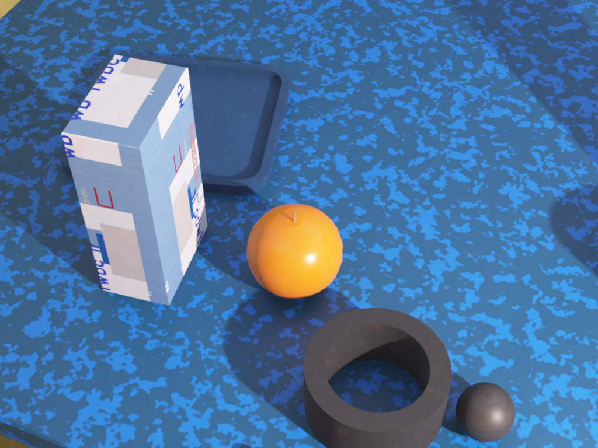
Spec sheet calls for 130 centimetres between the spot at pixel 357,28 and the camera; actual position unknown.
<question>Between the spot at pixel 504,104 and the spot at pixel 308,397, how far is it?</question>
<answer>About 41.5 centimetres.</answer>
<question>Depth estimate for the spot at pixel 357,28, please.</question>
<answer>102.5 centimetres.</answer>
